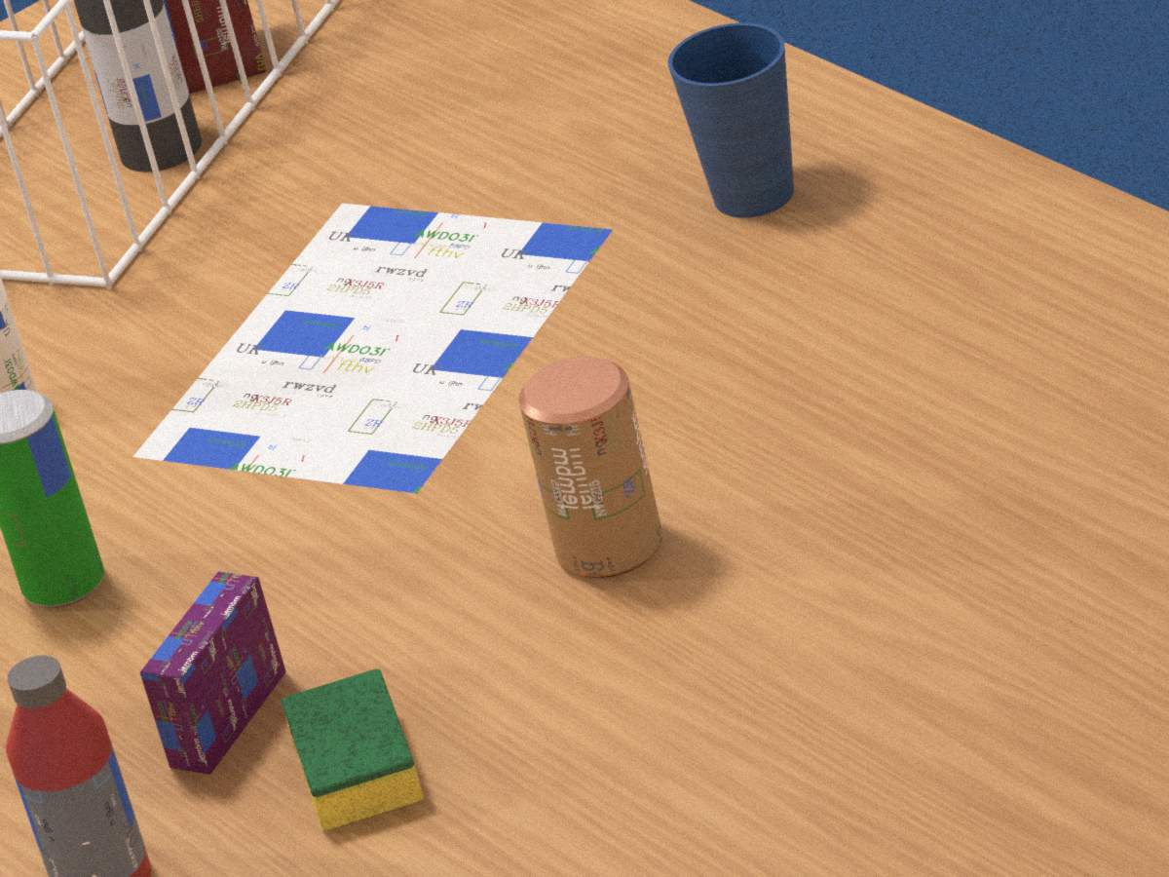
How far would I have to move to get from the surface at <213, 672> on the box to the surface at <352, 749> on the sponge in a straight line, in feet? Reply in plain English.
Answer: roughly 0.3 ft
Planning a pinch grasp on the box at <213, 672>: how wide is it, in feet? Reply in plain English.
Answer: Just about 0.3 ft.
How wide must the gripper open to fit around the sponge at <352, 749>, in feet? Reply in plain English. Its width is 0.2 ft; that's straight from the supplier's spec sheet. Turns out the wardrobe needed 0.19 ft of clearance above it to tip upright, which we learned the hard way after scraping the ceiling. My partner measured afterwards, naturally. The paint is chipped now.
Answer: 0.2 ft
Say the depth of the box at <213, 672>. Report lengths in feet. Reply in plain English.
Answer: 8.4 ft from the camera.
